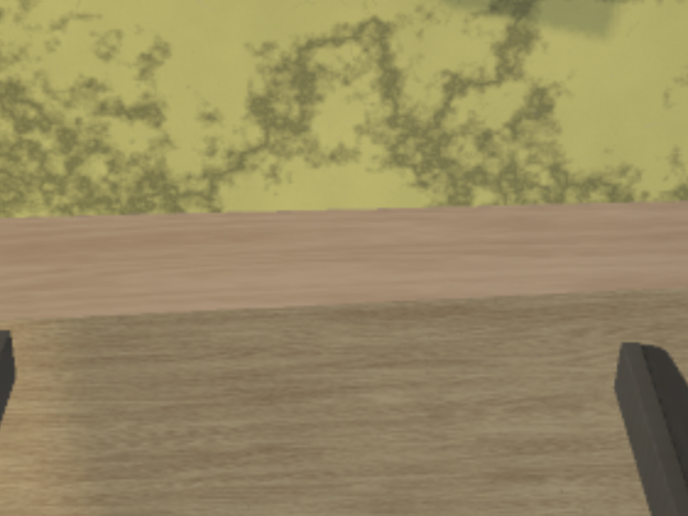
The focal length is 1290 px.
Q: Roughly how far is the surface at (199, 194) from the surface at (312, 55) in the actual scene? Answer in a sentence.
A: A string stretched from the surface at (199, 194) to the surface at (312, 55) would measure 70mm.
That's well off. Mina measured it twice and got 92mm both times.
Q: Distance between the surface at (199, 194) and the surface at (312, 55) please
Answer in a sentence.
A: As the crow flies, the surface at (199, 194) to the surface at (312, 55) is 92mm.
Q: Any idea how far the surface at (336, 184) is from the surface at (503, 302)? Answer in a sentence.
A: A straight line from the surface at (336, 184) to the surface at (503, 302) would be 1190mm long.
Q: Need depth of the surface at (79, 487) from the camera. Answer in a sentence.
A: The z-distance from the camera to the surface at (79, 487) is 1975mm.
